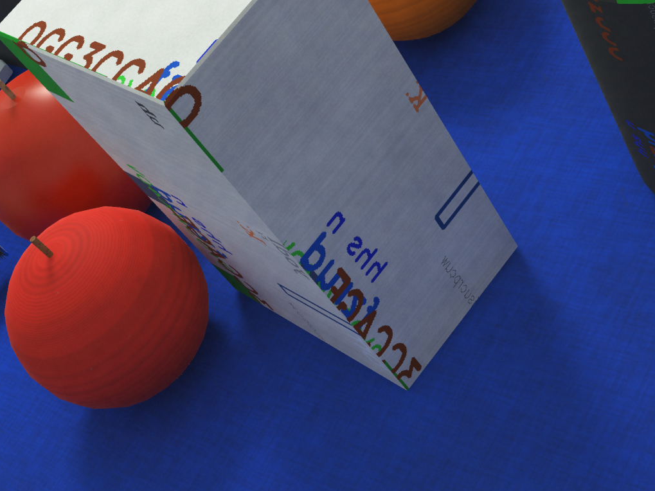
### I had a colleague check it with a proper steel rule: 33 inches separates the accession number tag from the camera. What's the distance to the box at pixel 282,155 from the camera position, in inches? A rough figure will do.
~12 inches

